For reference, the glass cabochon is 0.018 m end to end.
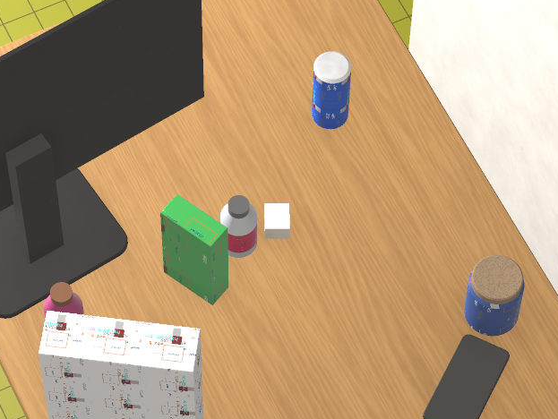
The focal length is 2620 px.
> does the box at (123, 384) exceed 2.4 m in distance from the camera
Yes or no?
yes
